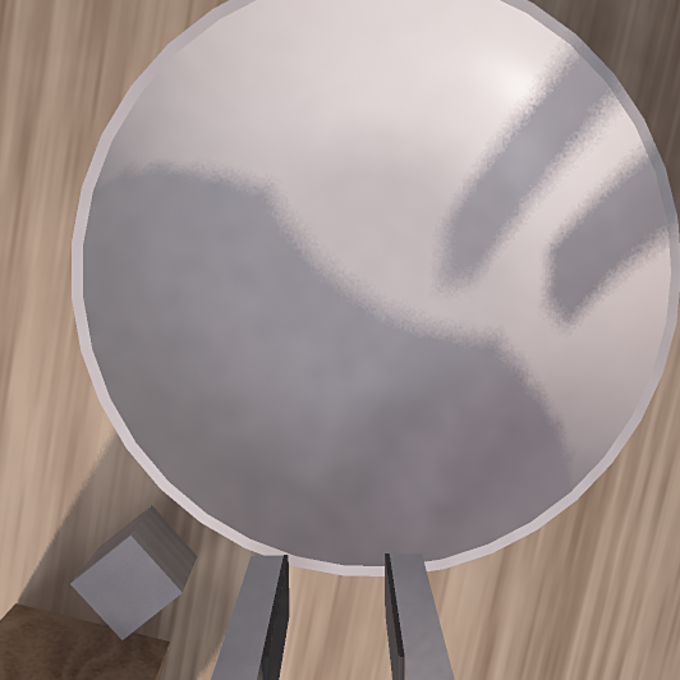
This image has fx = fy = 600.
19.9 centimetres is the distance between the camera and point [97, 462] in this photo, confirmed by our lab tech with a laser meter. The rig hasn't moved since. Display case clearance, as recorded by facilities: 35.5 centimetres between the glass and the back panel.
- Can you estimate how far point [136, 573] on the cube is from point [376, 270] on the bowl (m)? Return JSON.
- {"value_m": 0.118}
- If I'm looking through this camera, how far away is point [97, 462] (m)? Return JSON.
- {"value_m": 0.199}
